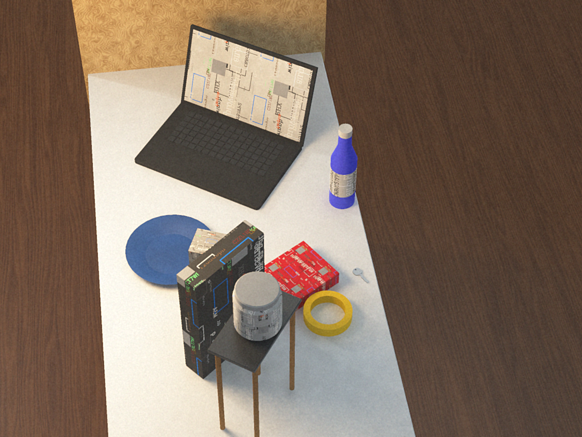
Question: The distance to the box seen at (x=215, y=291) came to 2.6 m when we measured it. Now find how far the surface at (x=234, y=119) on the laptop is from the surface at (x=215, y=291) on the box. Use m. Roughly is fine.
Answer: About 0.8 m.

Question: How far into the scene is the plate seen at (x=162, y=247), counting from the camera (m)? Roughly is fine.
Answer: About 3 m.

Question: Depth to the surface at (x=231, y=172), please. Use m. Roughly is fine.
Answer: About 3.2 m.

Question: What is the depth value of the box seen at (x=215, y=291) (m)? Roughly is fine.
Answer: 2.6 m.

